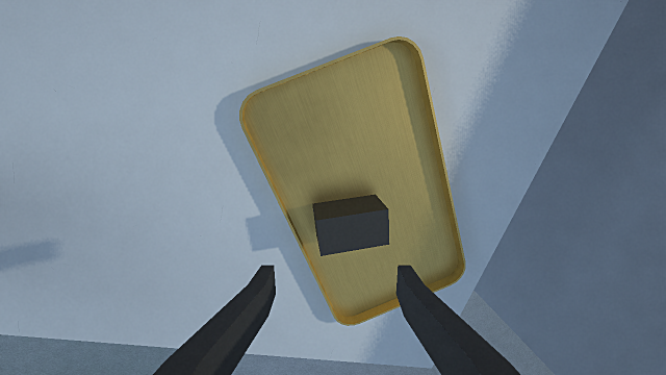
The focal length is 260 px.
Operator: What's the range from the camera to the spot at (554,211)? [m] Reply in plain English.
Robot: About 0.6 metres.
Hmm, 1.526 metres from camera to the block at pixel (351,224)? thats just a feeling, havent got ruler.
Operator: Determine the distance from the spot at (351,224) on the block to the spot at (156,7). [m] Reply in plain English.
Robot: Close to 0.259 metres.
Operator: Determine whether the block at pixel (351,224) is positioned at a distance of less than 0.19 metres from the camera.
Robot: no
